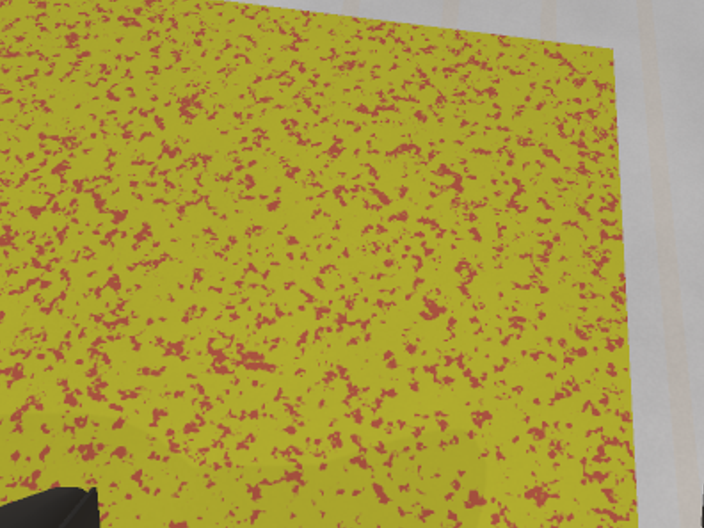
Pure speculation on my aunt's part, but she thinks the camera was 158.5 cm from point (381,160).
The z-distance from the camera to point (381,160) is 18.5 cm.
